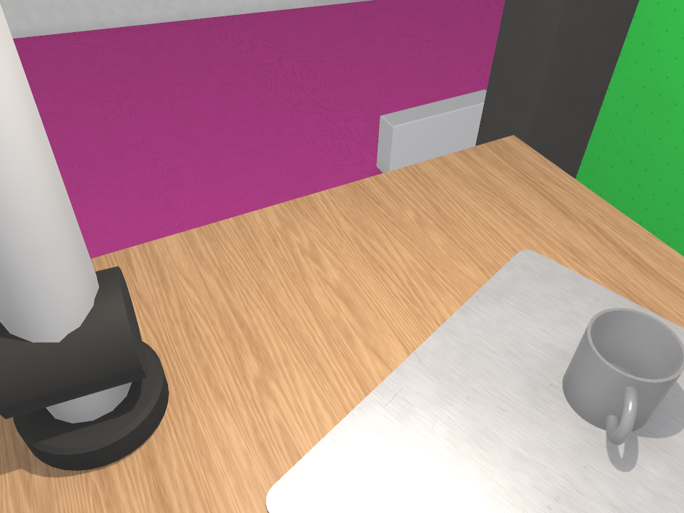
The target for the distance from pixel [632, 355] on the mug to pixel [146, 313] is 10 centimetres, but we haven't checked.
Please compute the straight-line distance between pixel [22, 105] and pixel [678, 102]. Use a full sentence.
Going straight from pixel [22, 105] to pixel [678, 102] covers 89.1 centimetres.
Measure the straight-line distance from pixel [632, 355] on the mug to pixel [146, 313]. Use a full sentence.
The Euclidean distance from pixel [632, 355] on the mug to pixel [146, 313] measures 50.1 centimetres.
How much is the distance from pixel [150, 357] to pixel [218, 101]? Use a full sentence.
The 3D distance between pixel [150, 357] and pixel [218, 101] comes to 217.7 centimetres.
